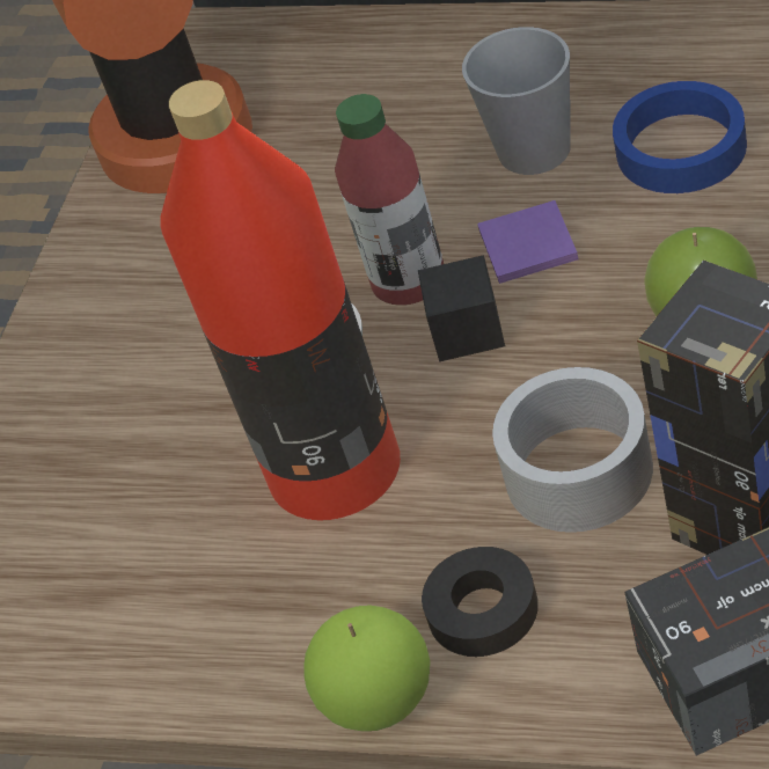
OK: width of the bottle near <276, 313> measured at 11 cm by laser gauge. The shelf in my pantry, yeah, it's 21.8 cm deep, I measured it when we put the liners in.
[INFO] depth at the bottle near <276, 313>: 142.8 cm
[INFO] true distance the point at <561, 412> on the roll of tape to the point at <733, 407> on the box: 28.8 cm
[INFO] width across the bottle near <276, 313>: 11 cm
